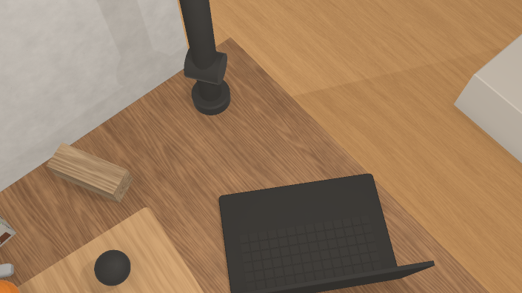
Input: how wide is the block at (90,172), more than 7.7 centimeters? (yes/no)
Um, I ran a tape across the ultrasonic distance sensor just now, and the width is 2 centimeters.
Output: No.
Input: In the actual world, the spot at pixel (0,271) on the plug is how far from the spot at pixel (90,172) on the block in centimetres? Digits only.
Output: 24.8
